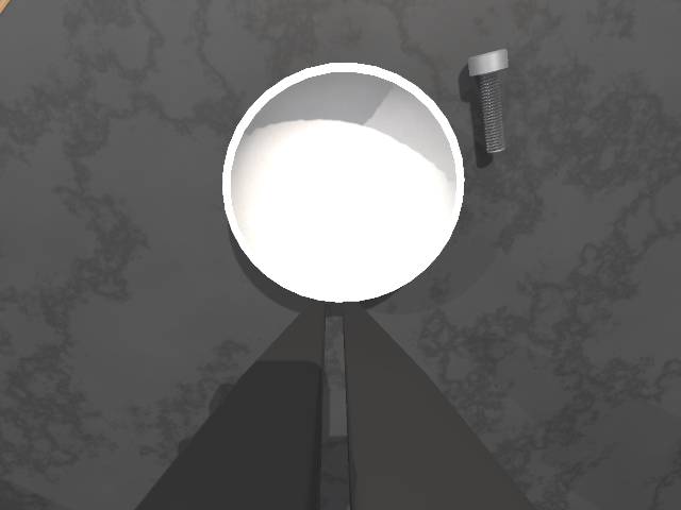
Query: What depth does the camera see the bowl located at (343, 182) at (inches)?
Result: 7.3
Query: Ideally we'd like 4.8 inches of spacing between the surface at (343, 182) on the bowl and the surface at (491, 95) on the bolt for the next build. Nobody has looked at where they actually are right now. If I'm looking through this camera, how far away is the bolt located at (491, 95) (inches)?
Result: 6.7
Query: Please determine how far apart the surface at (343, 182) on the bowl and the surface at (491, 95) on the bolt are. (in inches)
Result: 2.8
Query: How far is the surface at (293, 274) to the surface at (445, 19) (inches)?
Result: 4.9
